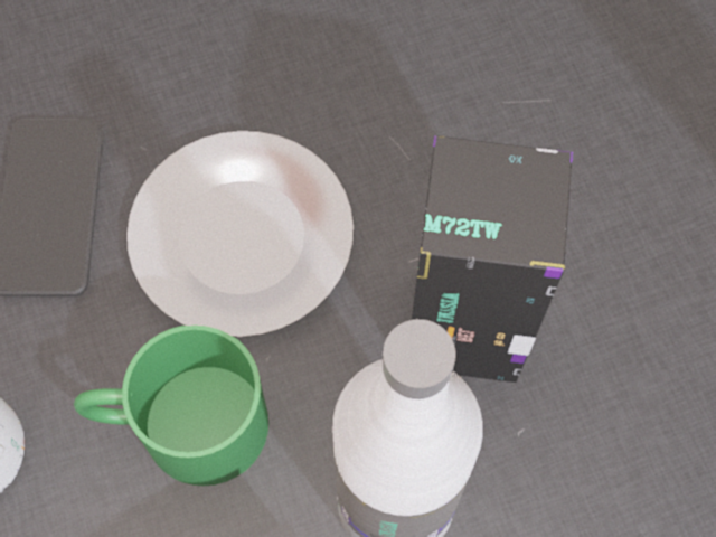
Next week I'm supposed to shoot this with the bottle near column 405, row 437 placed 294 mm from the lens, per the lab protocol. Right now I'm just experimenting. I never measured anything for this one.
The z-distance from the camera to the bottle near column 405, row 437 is 540 mm.
